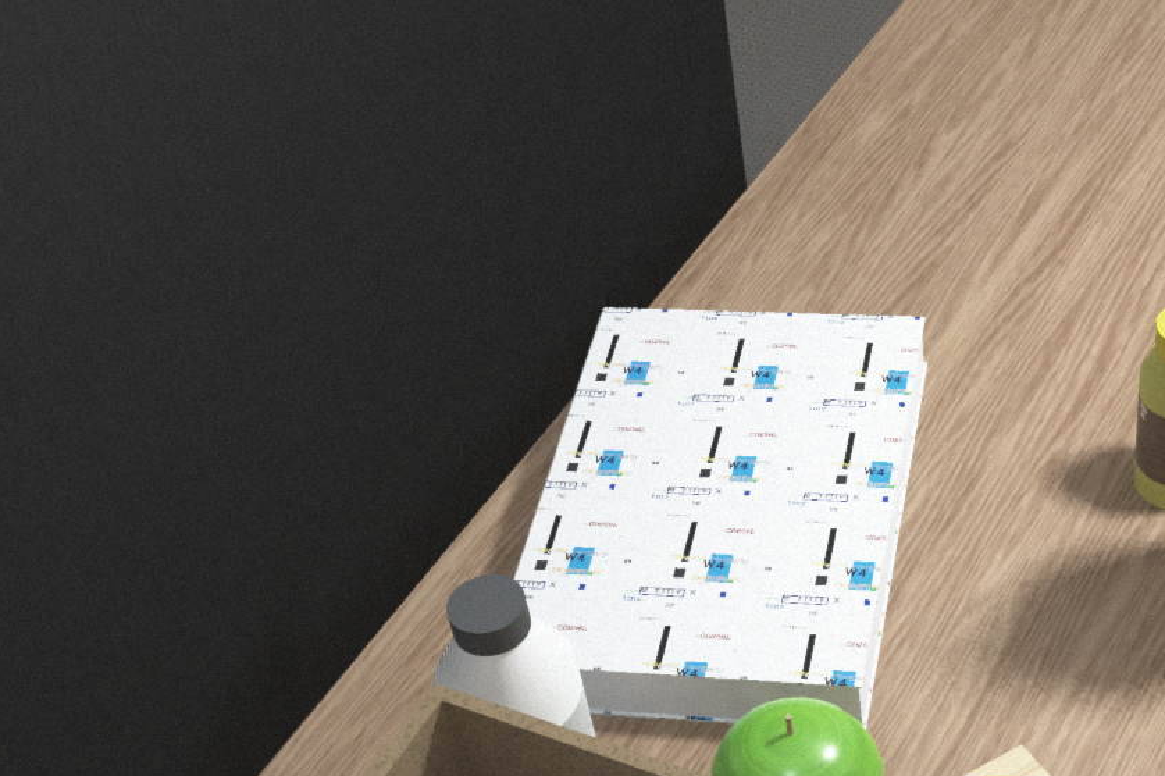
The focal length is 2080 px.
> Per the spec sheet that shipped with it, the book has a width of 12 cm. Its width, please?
The book measures 12 cm across.
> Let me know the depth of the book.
The book has a depth from the camera of 68.2 cm.
